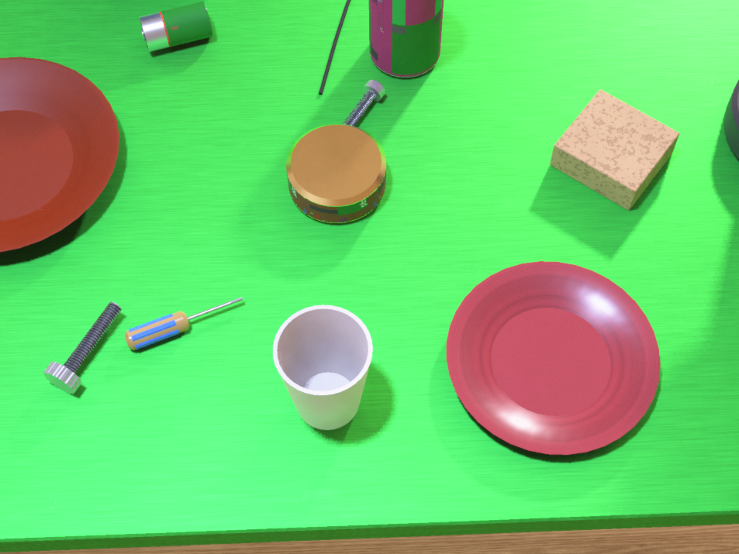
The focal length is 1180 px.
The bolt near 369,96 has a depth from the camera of 41.5 inches.
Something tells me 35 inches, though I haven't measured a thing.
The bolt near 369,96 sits 41.5 inches from the camera.
